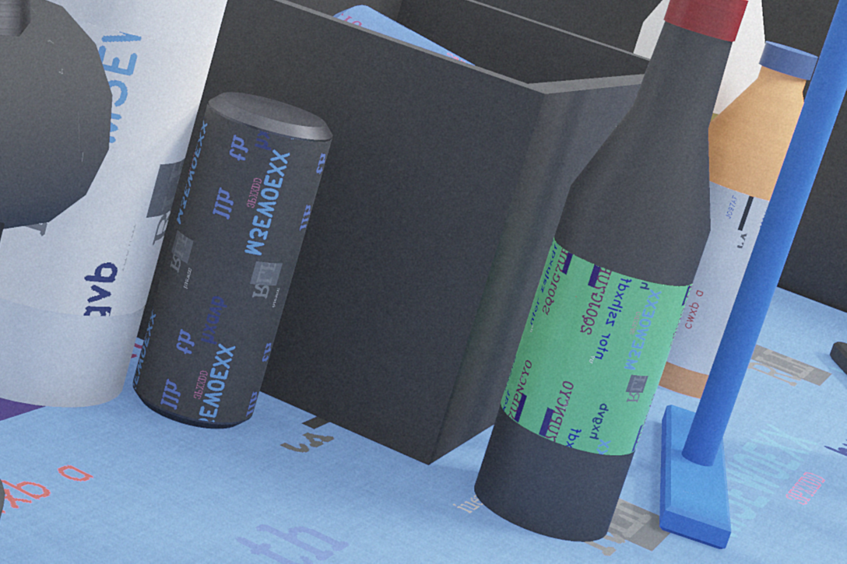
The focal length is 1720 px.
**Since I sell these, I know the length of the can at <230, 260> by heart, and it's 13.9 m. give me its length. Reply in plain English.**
It looks closer to 13.9 cm, so I'd double-check that 13.9 m.

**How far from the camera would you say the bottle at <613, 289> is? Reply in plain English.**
That's 68.7 cm.

